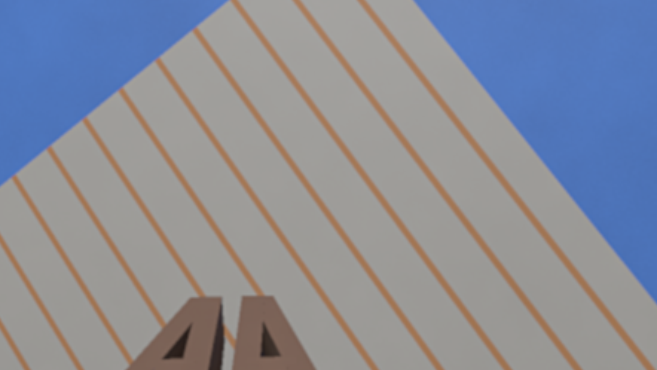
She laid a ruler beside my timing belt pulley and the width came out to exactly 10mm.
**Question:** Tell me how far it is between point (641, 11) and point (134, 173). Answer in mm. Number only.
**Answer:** 160

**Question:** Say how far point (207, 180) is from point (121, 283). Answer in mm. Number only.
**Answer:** 43

